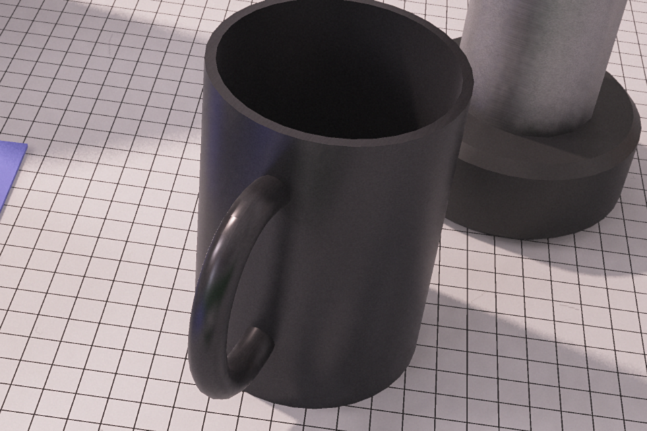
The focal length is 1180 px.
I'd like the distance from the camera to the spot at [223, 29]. around 32.2cm
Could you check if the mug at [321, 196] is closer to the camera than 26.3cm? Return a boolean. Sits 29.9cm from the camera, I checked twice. false
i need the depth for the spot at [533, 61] around 39cm
